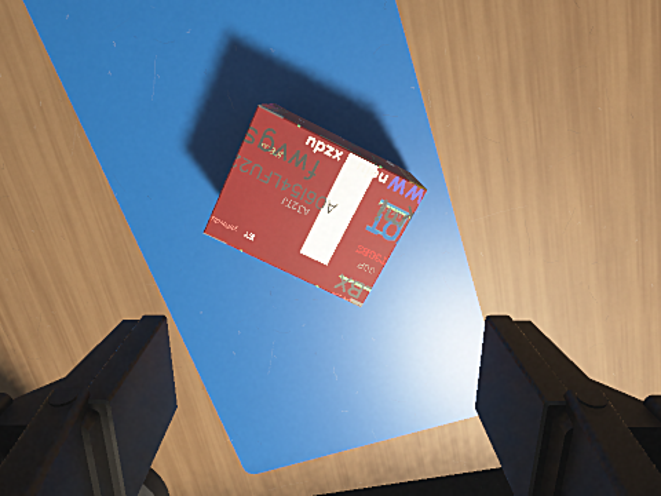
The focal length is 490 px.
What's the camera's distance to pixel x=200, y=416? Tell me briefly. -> 15.6 inches or so.
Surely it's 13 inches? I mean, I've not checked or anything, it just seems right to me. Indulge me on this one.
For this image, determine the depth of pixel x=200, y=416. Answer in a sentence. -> It's roughly 15.6 inches from the lens.
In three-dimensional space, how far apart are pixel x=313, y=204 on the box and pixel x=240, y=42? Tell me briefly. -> approx 4.9 inches
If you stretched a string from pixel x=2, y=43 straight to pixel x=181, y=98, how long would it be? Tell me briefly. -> Looks like 4.8 inches.
